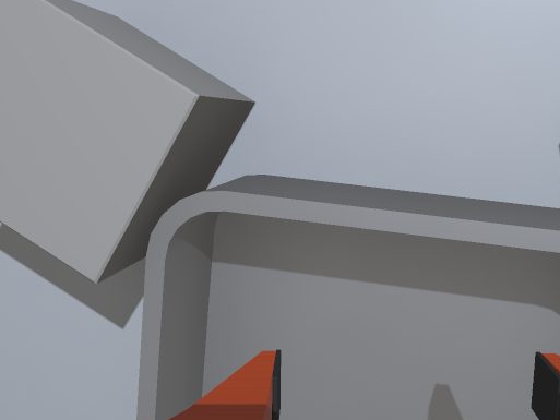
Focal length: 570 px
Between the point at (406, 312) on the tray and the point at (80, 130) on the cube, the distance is 128 mm.
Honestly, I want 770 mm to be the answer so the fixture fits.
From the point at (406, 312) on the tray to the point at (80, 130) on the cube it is 128 mm.
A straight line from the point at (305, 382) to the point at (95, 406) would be 91 mm long.
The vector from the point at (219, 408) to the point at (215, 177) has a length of 119 mm.
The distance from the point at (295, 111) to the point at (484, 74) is 69 mm.
